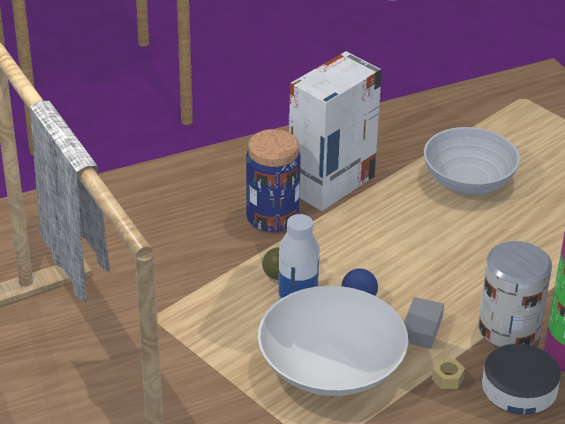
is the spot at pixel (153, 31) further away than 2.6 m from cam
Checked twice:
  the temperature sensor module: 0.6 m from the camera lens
yep
